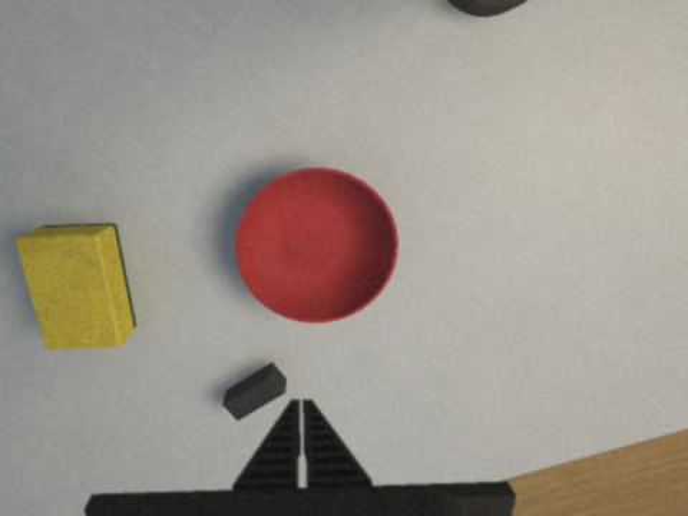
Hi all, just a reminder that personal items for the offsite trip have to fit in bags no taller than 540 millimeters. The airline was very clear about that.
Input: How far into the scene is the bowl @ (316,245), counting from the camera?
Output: About 371 millimeters
